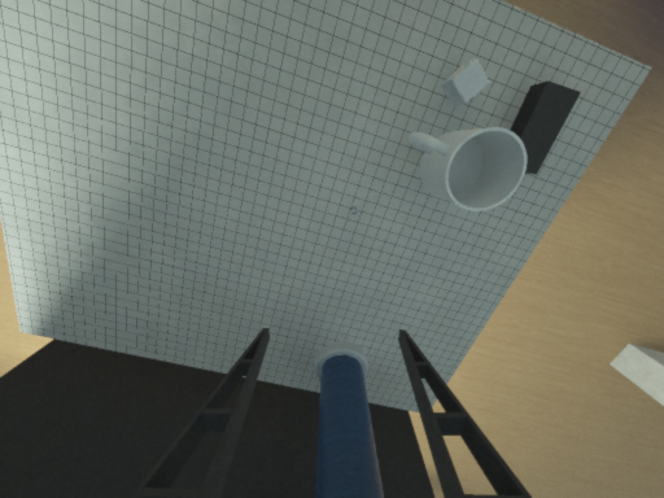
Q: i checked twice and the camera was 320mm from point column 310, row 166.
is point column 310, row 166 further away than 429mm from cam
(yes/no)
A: No
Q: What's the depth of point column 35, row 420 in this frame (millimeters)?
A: 371mm
